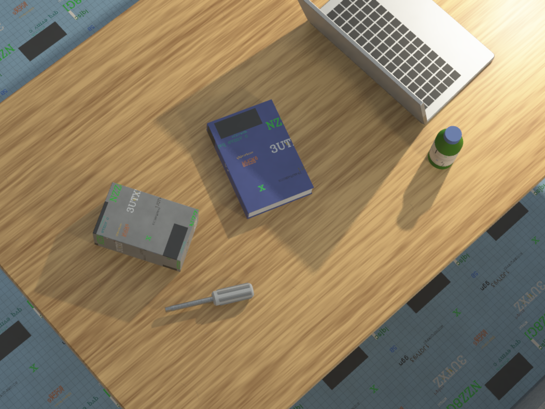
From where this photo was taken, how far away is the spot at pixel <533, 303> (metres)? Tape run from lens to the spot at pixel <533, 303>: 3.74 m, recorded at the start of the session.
3.74 m
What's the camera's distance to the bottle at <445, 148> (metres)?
2.88 m
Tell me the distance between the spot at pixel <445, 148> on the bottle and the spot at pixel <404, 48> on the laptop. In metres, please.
0.33 m
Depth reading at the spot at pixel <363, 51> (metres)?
2.8 m
